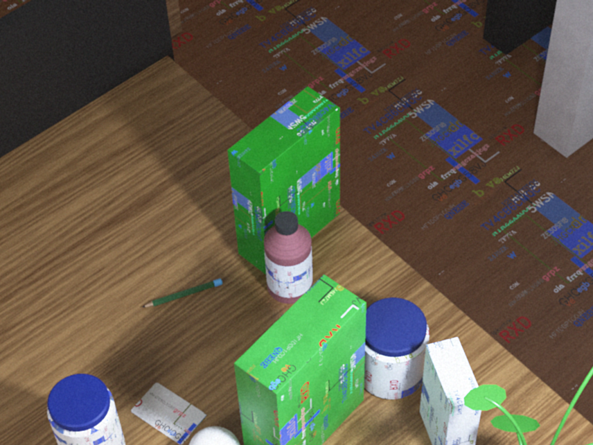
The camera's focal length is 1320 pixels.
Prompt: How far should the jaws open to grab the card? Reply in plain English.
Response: The card: about 0.05 m.

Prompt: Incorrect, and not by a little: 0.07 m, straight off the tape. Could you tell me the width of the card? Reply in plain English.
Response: 0.07 m

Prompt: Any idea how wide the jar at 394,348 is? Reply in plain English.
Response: 0.11 m

